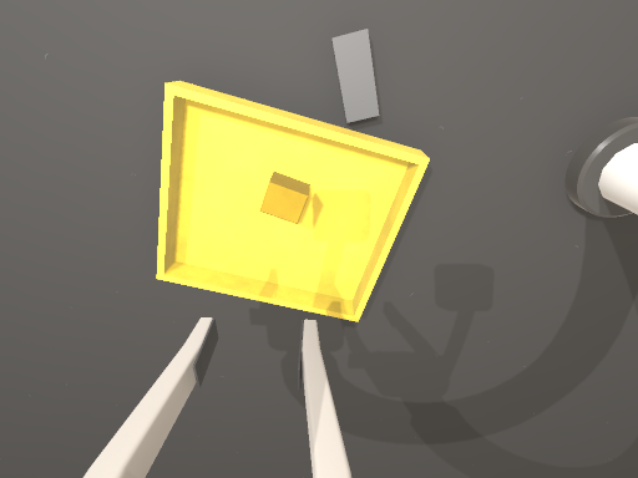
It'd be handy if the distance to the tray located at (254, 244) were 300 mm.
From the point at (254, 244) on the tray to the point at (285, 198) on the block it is 84 mm.
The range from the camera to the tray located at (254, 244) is 351 mm.
